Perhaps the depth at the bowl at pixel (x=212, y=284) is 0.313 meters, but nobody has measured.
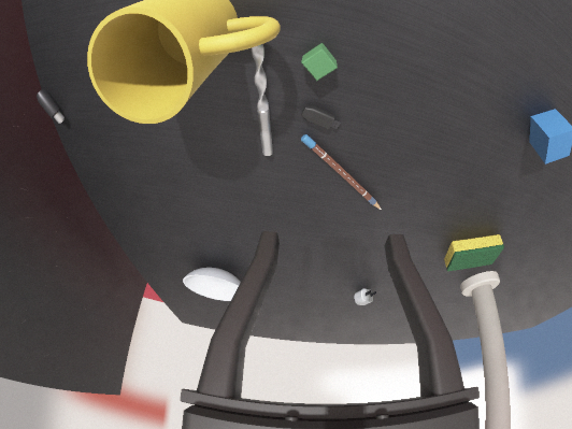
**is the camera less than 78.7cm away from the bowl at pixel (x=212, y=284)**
yes

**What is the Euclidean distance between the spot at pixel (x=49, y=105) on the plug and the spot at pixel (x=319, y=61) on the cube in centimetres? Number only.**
29.2

